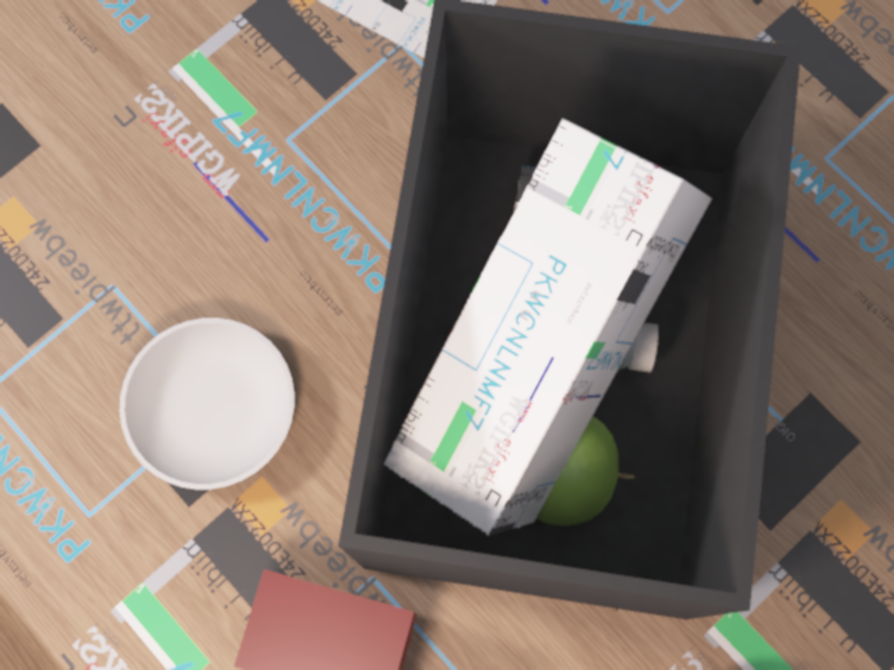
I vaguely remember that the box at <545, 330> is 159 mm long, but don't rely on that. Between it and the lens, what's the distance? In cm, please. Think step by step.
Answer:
Physical size ≈ 20.7 cm
Edge pixels: (451, 509), (637, 157)
Apparent size = √((637 − 451)² + (509 − 157)²) = 398 px
Focal length ≈ 1230 px
Depth = focal length × physical size / apparent size = 1230 × 20.7 / 398 = 64.0 cm
